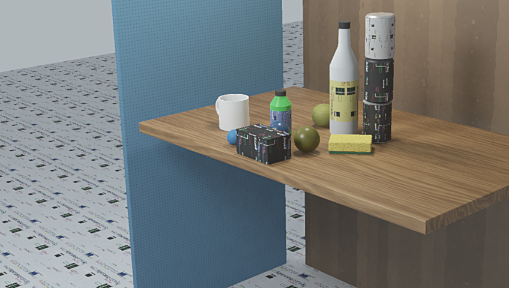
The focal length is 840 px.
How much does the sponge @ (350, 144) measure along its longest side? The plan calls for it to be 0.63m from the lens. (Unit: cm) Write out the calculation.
Depth ≈ 207.7 cm
Edge pixels: (329, 143), (371, 144)
Size in pixels = √((371 - 329)² + (144 - 143)²) = 42 px
Physical size = depth · size in pixels / focal length = 207.7 · 42 / 840 = 10.4 cm
